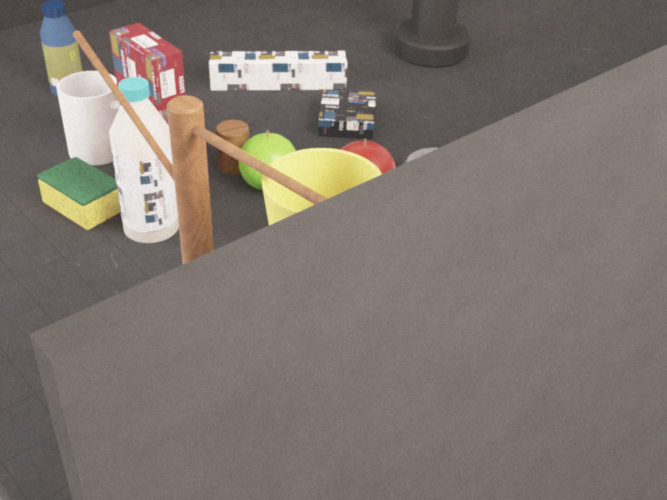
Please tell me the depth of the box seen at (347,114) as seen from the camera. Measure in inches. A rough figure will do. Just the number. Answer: 46
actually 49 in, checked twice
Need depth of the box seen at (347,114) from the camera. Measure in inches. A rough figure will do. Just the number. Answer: 49
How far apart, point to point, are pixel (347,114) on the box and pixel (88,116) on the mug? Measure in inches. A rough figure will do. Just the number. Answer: 14
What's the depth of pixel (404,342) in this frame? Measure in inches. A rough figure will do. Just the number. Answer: 22
